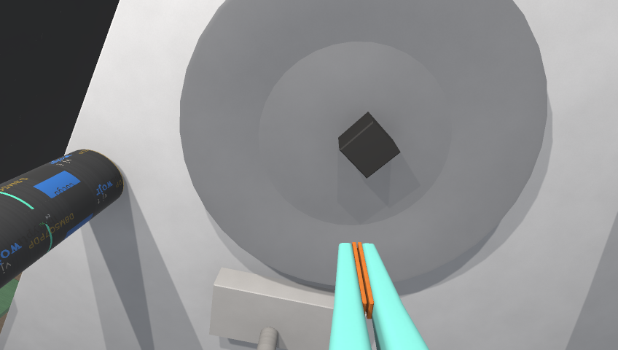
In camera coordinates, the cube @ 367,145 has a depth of 21 cm.
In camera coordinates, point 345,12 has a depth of 20 cm.
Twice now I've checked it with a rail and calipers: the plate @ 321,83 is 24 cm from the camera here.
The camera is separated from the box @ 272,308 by 32 cm.
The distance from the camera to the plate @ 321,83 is 24 cm.
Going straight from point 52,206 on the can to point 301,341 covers 27 cm.
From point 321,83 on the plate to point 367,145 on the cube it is 6 cm.
